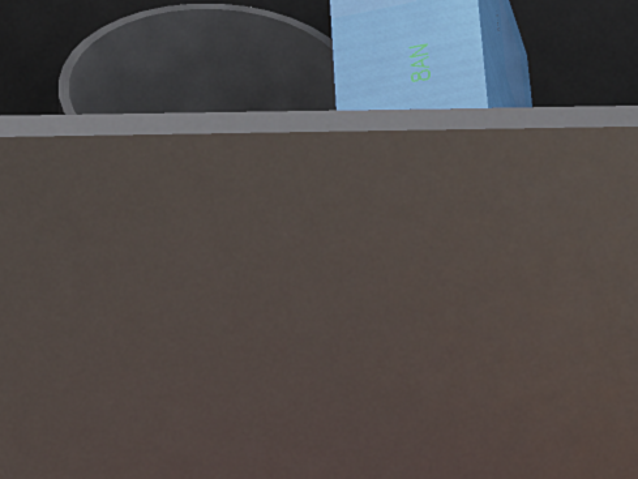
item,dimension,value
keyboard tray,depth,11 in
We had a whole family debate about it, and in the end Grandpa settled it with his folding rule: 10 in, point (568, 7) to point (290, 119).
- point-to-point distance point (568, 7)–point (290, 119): 10 in
